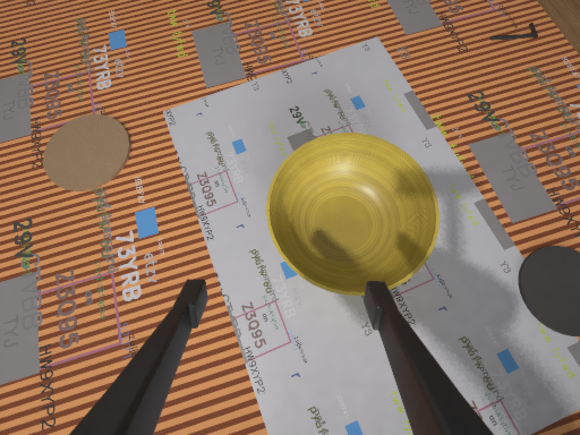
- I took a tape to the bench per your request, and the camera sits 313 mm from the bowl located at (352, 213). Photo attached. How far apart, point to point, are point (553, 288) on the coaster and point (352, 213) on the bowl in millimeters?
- about 208 mm
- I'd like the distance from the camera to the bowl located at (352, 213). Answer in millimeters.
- 313 mm
